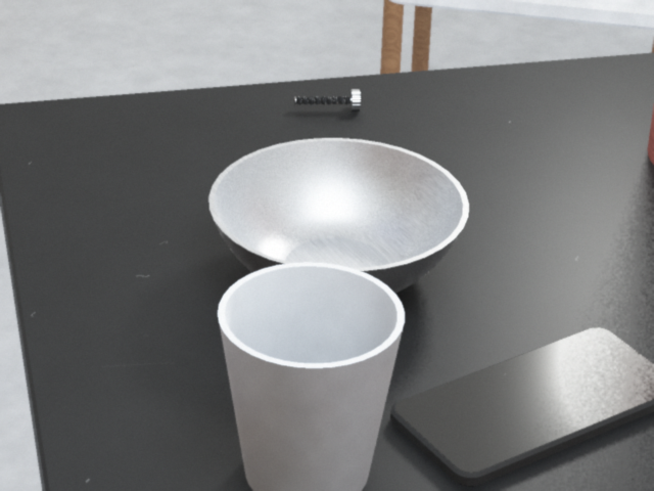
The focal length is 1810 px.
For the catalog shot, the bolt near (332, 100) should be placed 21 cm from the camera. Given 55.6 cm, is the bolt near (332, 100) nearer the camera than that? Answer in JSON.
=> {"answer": false}
